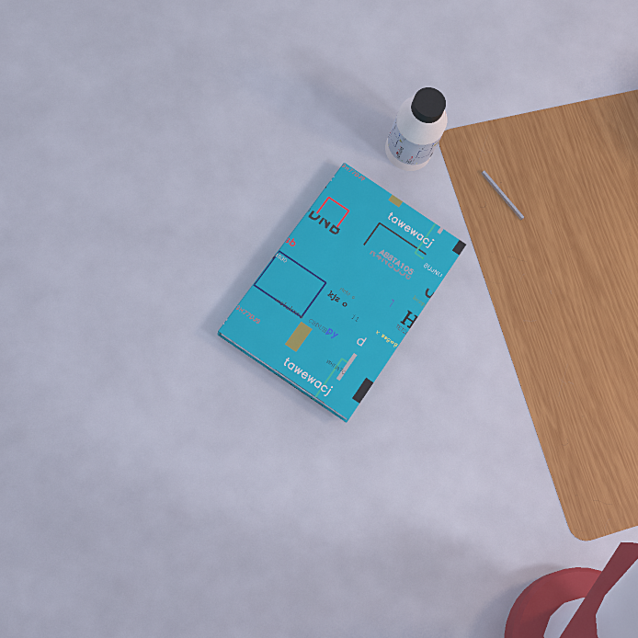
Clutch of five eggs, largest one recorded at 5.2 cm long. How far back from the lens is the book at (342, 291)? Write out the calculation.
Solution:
True size: about 14.0 cm
Endpoints: (280, 248), (406, 333)
Size in the image = sqrt((406 - 280)^2 + (333 - 248)^2) = 152 px
Focal length: about 1210 px
Distance from the camera = focal length * true size / size in the image = 1210 * 14.0 / 152 = 111.4 cm
